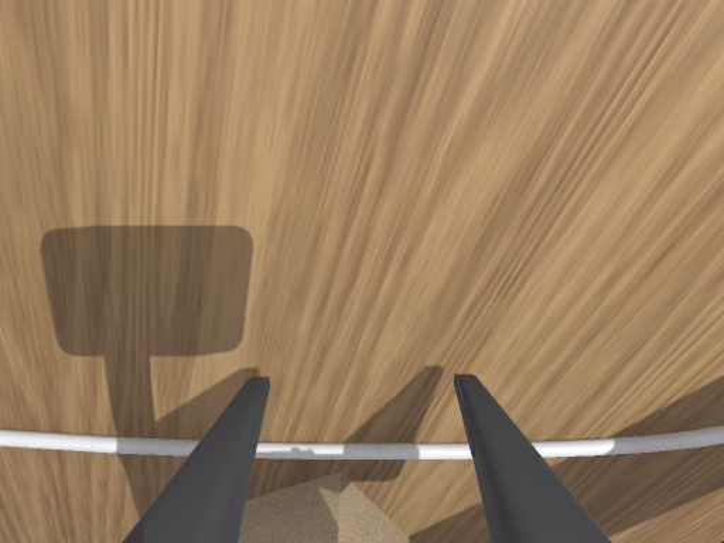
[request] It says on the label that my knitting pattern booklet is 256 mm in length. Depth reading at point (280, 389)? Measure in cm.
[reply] 17.4 centimetres.
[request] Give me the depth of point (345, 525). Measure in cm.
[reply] 19.2 centimetres.
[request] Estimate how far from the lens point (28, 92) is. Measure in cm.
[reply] 10.9 centimetres.
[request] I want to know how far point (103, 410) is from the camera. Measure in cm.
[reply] 18.2 centimetres.
